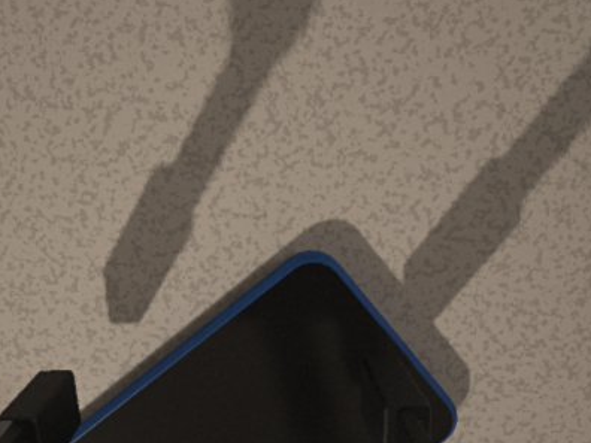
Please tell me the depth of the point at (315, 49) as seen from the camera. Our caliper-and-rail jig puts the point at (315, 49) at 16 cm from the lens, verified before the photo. 16 cm
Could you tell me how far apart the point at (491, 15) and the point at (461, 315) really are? 10.2 cm
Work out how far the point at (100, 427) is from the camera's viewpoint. 16.4 cm
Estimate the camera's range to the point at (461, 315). 17.8 cm
